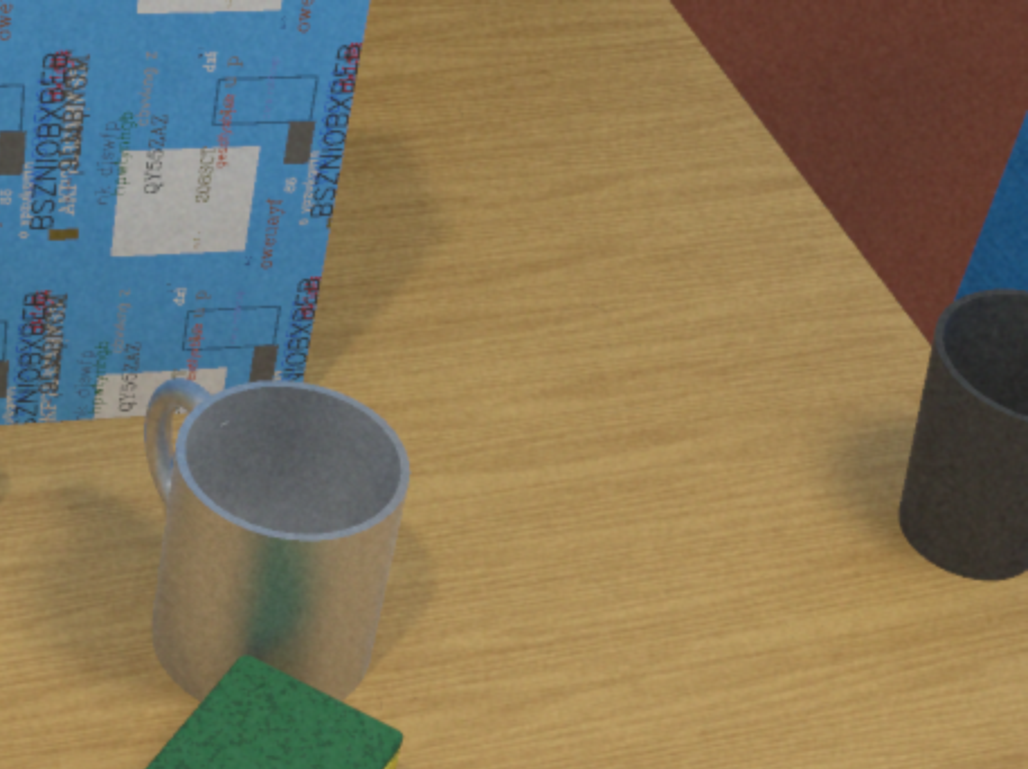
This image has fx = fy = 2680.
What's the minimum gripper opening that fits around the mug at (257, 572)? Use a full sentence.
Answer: The mug at (257, 572) has a width of 3.1 inches.
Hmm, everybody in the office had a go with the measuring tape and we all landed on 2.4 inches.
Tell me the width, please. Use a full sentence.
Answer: Edge to edge, the mug at (257, 572) spans 2.4 inches.
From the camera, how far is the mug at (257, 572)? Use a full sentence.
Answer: The distance from the camera to the mug at (257, 572) is 26.8 inches.
